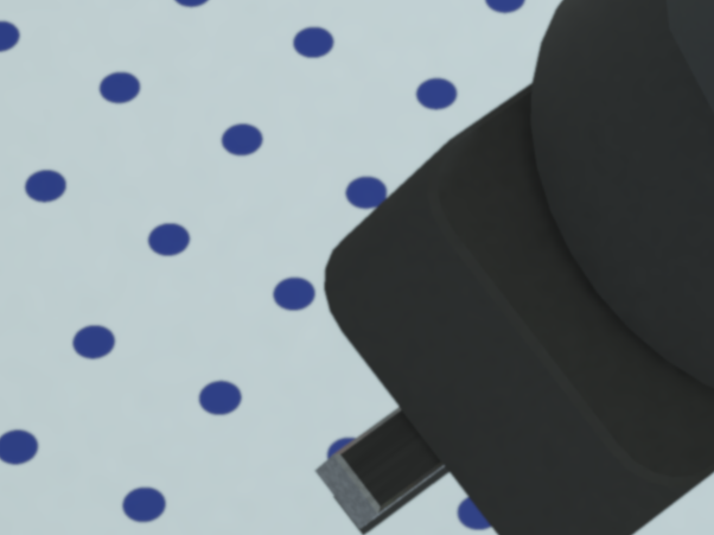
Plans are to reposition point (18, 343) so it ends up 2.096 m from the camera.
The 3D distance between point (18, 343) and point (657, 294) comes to 1.617 m.
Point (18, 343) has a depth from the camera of 2.266 m.
